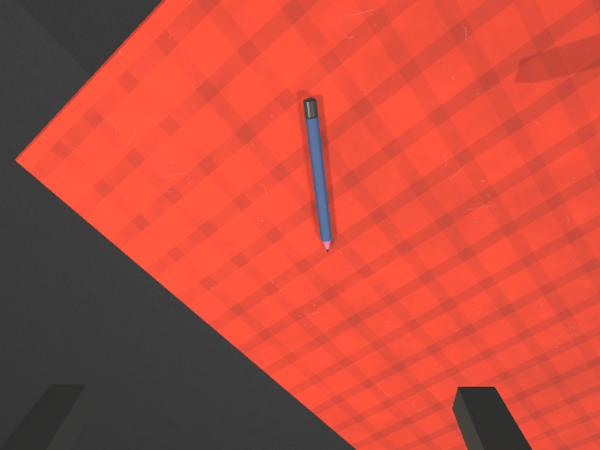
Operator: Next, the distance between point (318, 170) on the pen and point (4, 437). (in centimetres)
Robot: 243.4
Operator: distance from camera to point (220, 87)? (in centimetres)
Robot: 28.2
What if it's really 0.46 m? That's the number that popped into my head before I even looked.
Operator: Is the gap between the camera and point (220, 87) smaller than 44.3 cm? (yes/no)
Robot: yes
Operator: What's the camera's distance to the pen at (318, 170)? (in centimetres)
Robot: 30
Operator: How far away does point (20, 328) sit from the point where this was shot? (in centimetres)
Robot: 157.7
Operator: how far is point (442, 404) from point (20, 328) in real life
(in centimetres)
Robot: 174.8
